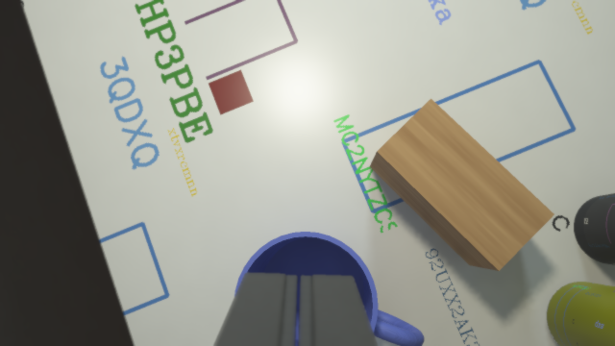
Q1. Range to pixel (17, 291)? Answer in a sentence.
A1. That's 679 mm.

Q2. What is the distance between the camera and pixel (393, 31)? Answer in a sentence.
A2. It's about 387 mm away.

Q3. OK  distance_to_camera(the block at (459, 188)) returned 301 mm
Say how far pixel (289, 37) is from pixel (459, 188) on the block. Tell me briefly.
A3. 189 mm

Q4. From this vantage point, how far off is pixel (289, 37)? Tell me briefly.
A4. 391 mm from the camera.

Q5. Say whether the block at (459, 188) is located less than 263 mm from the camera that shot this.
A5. No

